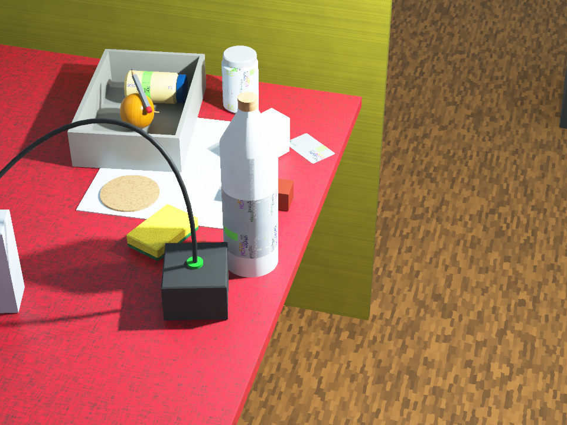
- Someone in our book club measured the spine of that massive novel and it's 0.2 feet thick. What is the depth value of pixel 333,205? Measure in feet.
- ~8.6 feet.
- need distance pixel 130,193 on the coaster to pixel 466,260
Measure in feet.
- ~4.6 feet.
